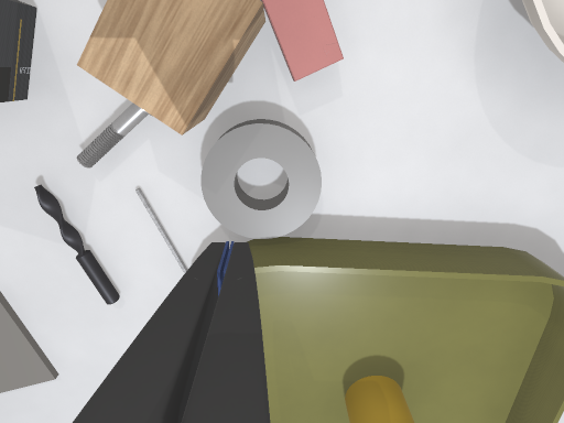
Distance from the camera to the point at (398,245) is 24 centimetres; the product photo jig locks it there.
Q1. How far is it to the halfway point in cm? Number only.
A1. 12

